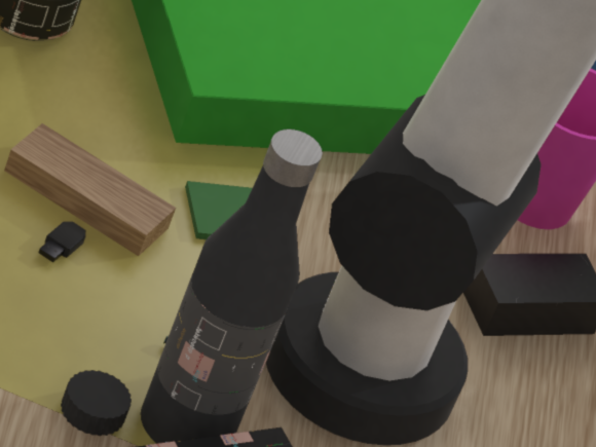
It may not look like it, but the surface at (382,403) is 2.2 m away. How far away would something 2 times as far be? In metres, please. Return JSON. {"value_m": 4.4}
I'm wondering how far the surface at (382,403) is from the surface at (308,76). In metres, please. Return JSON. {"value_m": 0.3}
